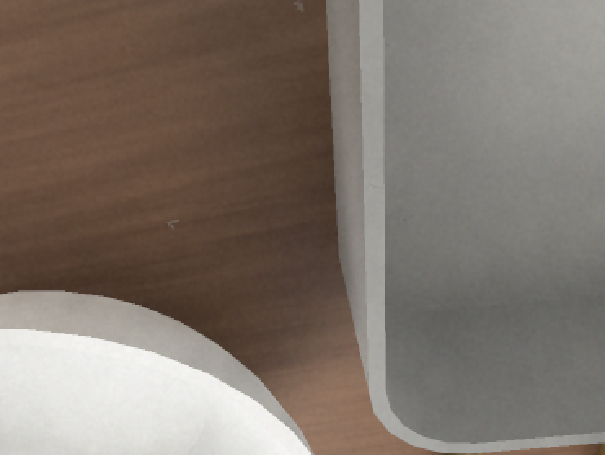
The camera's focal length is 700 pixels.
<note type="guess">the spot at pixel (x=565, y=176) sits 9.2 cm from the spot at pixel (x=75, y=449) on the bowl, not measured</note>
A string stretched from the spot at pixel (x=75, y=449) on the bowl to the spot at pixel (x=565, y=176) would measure 12.3 cm.
